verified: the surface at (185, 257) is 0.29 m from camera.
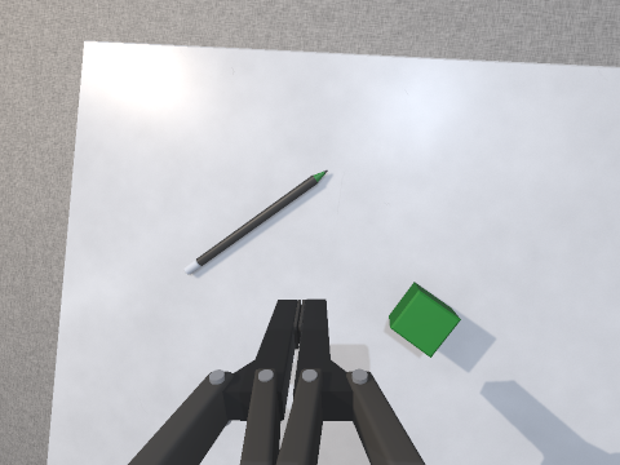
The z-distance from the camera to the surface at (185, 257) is 0.29 m.
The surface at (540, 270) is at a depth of 0.23 m.
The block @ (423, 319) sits 0.22 m from the camera.
